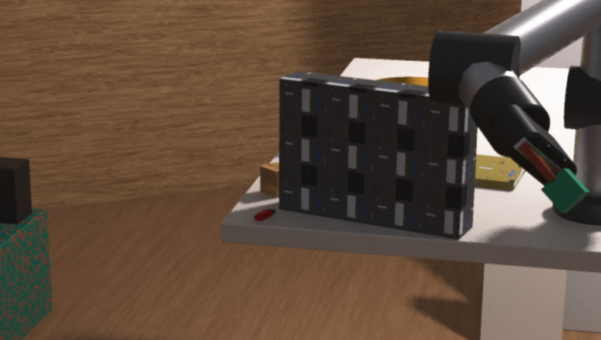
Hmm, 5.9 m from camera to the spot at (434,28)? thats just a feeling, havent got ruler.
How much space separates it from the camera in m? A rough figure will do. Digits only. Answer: 4.9
